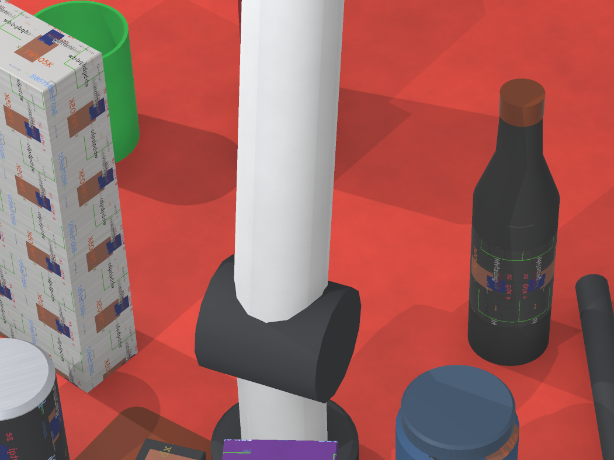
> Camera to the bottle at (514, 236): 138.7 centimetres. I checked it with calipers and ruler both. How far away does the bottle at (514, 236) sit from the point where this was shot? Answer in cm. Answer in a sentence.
That's given as 138.7 centimetres.
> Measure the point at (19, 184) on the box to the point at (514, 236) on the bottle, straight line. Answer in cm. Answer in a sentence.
It comes to 33.7 centimetres.
